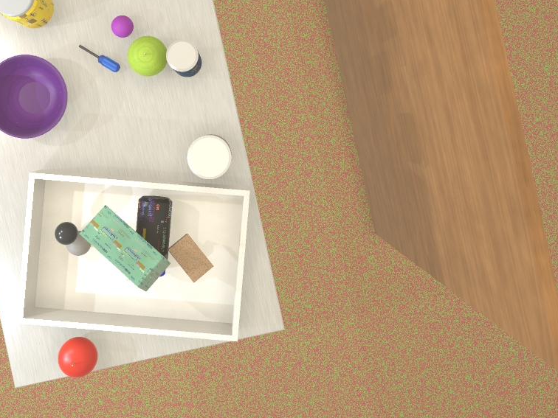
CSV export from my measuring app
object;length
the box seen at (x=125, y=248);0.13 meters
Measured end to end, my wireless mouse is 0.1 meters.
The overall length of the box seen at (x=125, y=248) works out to 0.13 meters.
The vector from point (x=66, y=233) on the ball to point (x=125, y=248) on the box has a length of 0.12 meters.
